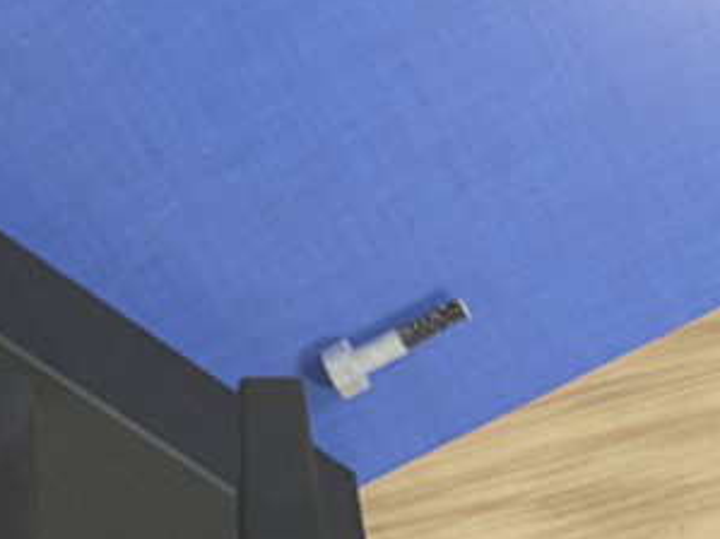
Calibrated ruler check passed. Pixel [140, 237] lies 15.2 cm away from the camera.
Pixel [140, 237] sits 15.2 cm from the camera.
